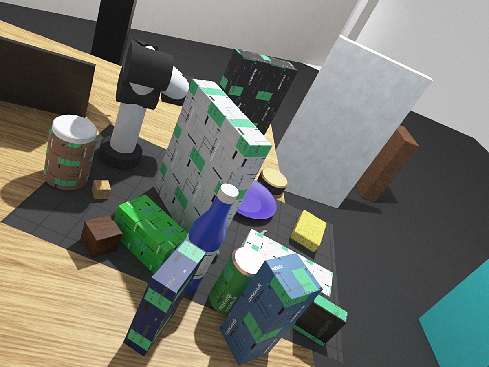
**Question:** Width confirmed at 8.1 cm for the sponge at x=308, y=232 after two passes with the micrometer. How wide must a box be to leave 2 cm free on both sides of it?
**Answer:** 12.1 cm.

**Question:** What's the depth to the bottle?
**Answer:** 67.9 cm.

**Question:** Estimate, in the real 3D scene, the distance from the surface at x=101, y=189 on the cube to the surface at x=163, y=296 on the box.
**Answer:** 39.2 cm.

